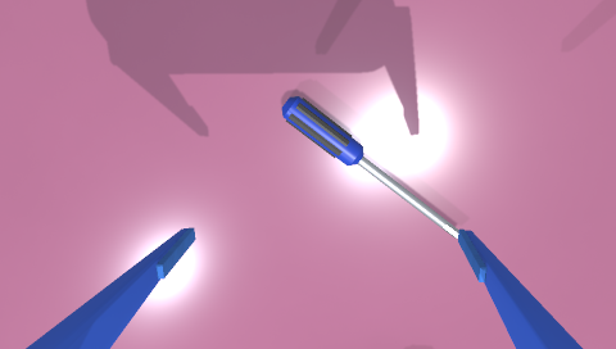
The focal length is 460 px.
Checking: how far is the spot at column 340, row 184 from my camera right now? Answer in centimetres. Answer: 23.5 cm
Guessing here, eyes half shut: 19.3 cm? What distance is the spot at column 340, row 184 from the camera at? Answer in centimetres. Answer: 23.5 cm
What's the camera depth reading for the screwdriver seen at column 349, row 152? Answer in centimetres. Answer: 21.6 cm
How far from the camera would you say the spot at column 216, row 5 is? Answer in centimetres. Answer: 21.2 cm
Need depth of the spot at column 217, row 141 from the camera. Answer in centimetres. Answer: 23.3 cm
